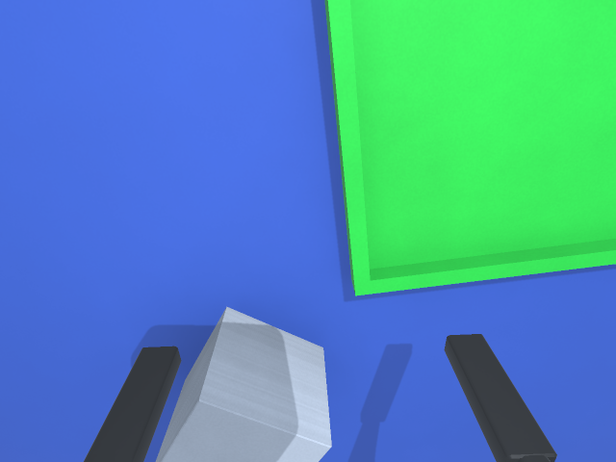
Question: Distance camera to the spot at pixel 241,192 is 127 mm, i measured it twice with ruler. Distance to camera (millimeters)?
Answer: 127 mm

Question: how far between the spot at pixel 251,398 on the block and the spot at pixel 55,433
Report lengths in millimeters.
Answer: 129 mm

